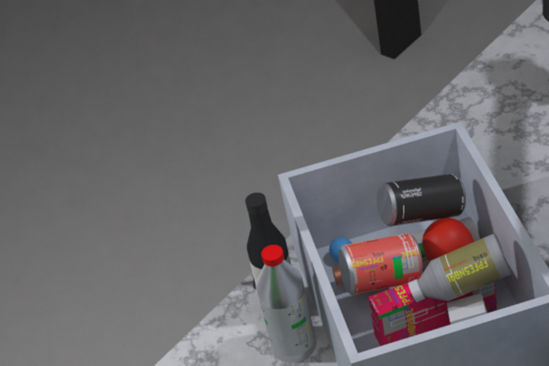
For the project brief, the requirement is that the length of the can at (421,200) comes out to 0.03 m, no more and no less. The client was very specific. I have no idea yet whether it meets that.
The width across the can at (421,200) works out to 0.06 m.
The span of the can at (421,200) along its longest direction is 0.13 m.
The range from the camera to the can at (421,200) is 1.83 m.
